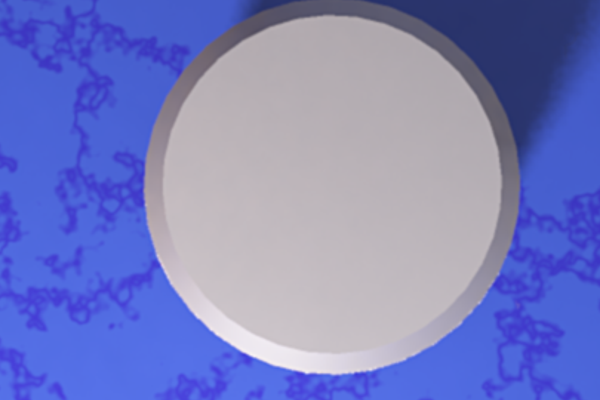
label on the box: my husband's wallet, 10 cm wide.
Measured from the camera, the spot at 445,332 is 38 cm away.
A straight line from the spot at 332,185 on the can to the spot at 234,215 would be 2 cm long.
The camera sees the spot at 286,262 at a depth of 38 cm.
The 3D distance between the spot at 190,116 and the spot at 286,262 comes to 3 cm.
